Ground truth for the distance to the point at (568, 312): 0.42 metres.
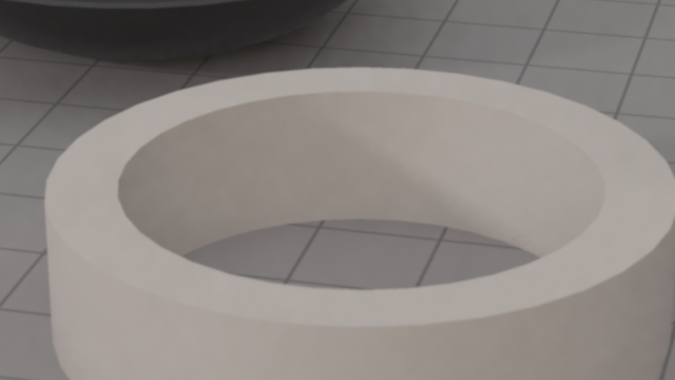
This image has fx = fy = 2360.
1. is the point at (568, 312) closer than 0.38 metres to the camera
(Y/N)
N
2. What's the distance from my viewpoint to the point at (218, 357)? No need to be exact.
0.42 metres
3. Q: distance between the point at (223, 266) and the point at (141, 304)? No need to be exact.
0.08 metres
